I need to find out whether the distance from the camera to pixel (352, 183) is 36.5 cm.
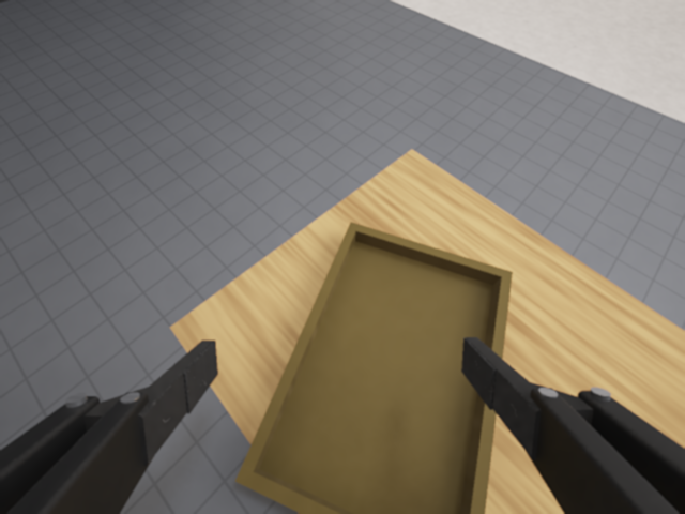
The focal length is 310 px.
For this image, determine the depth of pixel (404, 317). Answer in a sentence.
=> The z-distance from the camera to pixel (404, 317) is 21.5 cm.
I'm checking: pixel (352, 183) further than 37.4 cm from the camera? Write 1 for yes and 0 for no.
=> 0
